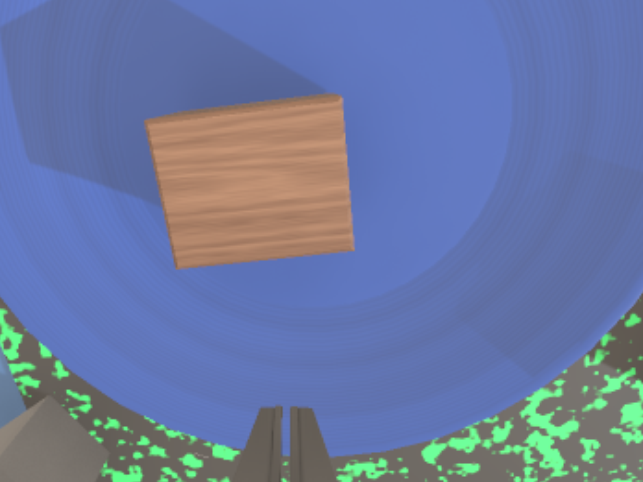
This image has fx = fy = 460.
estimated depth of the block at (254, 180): 10 cm
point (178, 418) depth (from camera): 14 cm
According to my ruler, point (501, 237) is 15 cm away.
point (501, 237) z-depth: 15 cm
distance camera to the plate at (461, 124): 14 cm
